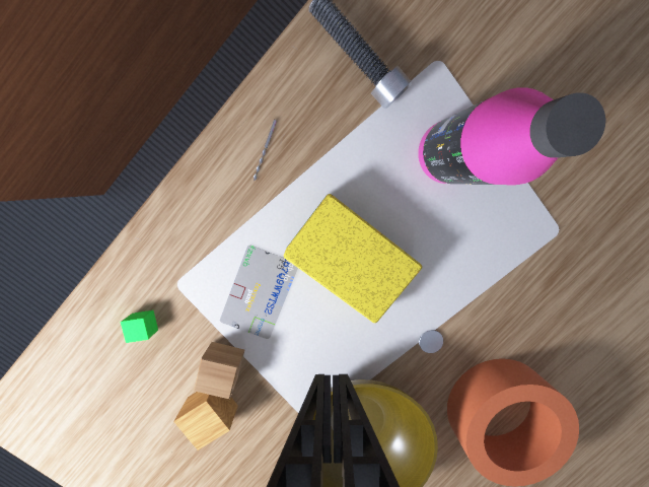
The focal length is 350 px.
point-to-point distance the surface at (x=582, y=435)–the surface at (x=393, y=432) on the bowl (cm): 21.8
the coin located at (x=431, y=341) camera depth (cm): 36.1
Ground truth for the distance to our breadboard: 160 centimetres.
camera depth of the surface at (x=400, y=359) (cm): 36.6
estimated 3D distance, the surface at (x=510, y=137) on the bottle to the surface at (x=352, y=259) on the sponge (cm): 15.9
